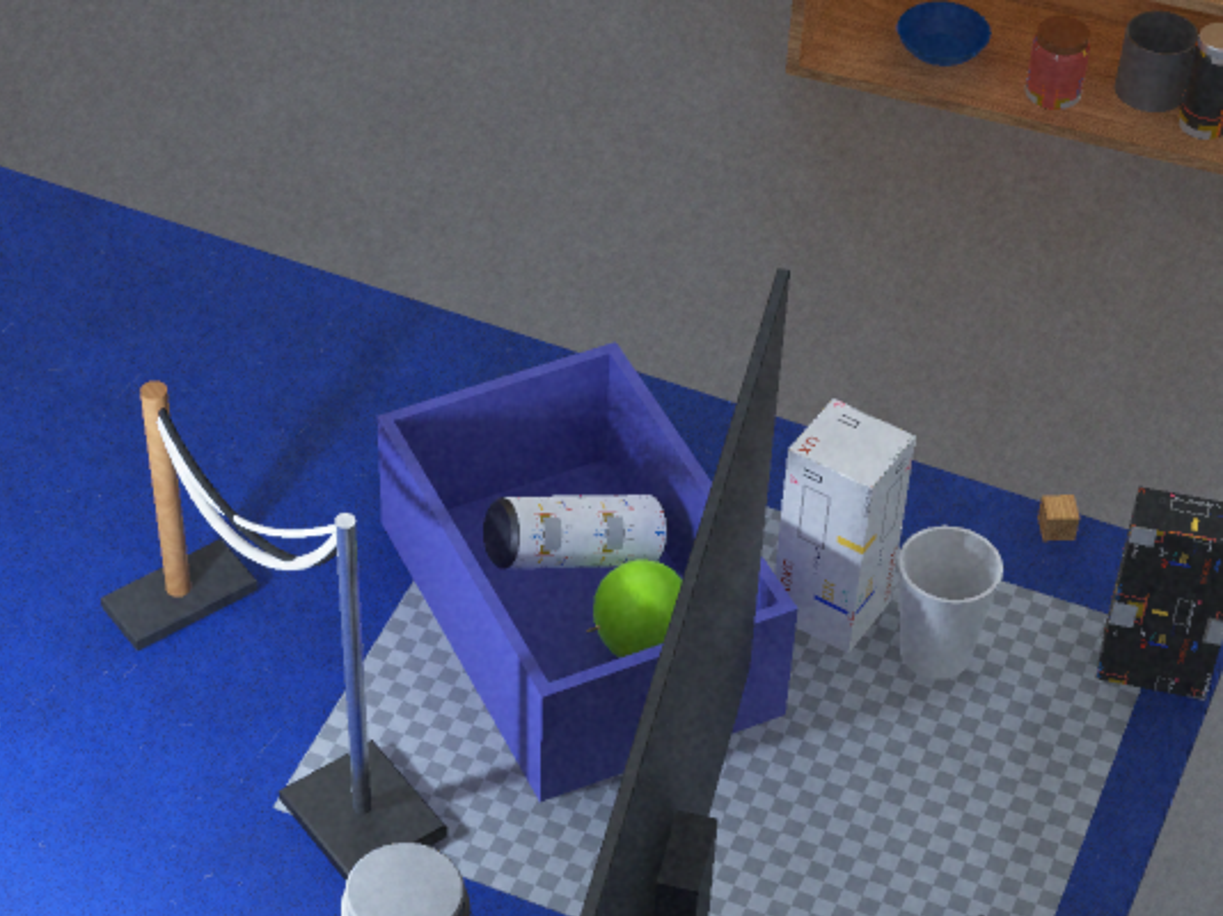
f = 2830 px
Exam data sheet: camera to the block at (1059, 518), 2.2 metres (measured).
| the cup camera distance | 2.13 metres. |
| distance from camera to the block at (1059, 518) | 2.2 metres. |
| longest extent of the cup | 0.11 metres. |
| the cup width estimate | 0.06 metres. |
